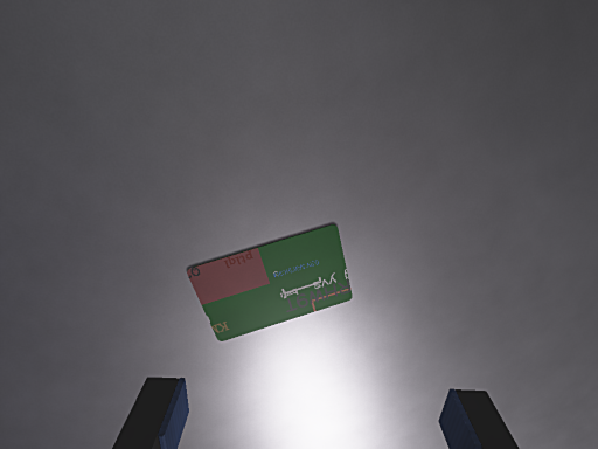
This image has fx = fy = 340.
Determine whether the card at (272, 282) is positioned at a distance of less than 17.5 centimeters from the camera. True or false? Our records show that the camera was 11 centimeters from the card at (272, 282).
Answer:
true
